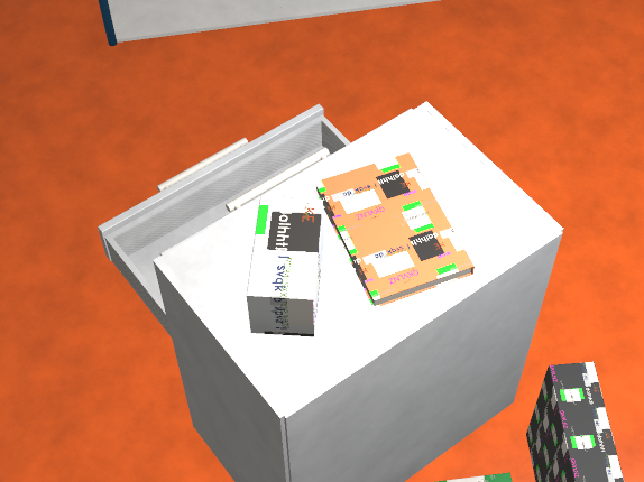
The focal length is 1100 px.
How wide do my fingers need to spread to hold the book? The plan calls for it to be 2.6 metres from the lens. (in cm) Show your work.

Depth ~ 124.2 cm
Edge pixels: (345, 252), (439, 205)
Size in pixels = sqrt((439 - 345)**2 + (252 - 205)**2) = 105 px
True size = depth * size in pixels / focal length = 124.2 * 105 / 1100 = 11.9 cm
